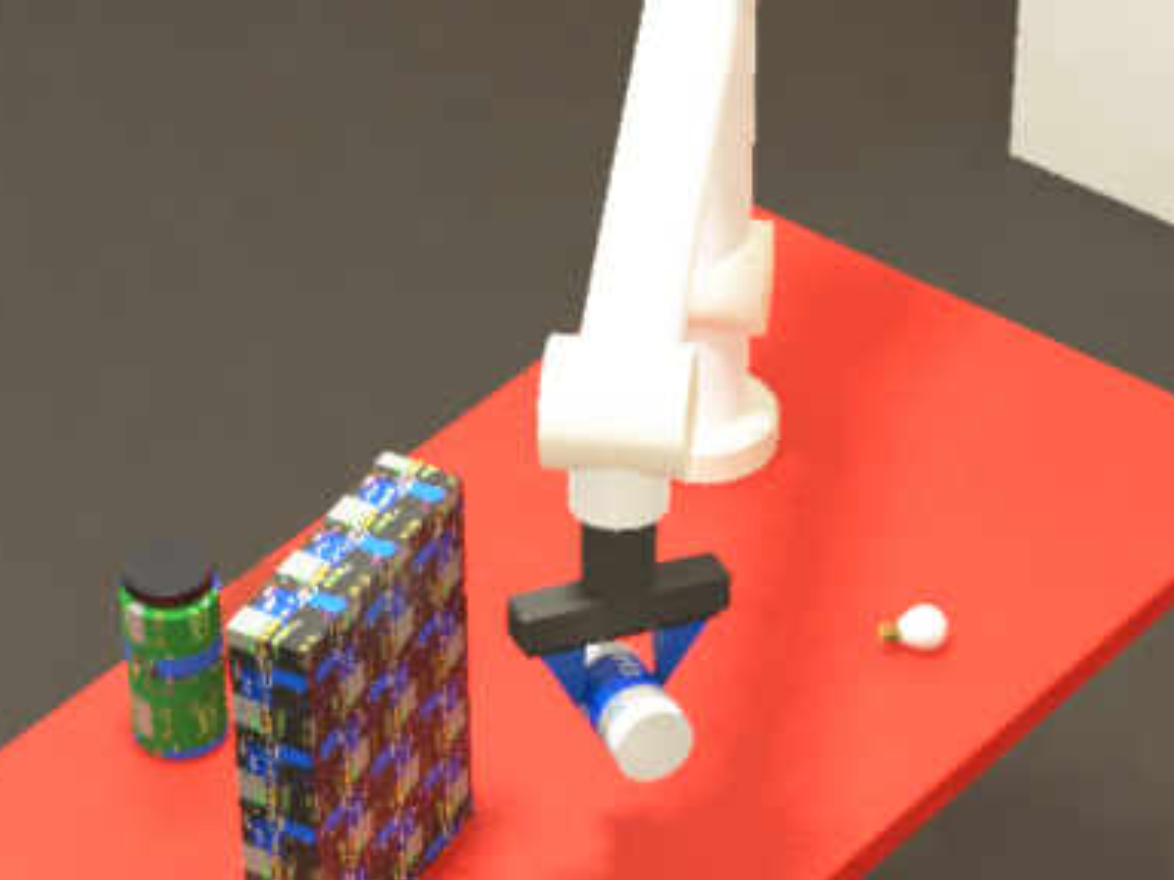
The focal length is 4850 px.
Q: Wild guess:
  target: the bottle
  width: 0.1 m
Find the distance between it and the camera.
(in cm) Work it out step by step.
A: Physical size ≈ 4.9 cm
Opposite edges: (598, 733), (659, 687)
Apparent size = √((659 − 598)² + (733 − 687)²) = 76 px
Depth = focal length × physical size ÷ apparent size = 4850 × 4.9 ÷ 76 = 312.7 cm
